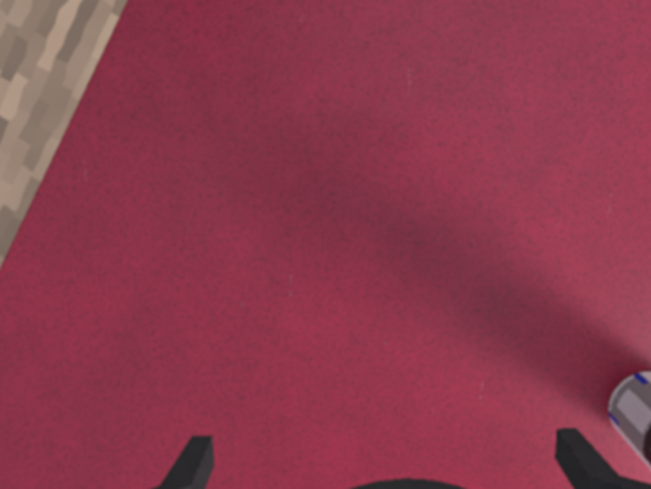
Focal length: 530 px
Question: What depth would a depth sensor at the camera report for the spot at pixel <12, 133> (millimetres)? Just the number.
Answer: 1247

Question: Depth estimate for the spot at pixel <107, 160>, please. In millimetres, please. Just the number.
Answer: 359

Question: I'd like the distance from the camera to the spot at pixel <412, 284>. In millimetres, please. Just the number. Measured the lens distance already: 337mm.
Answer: 337

